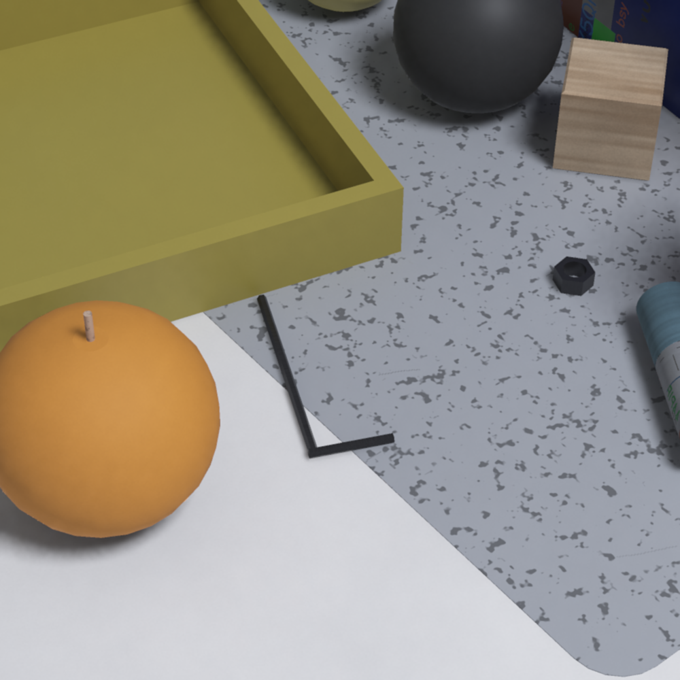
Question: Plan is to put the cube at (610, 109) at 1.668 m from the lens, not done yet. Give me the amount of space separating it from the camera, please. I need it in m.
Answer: Roughly 0.659 m.

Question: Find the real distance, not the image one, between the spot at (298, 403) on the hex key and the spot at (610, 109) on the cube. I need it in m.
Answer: Estimated: 0.172 m.

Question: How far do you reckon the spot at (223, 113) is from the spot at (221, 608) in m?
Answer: It comes to 0.242 m.

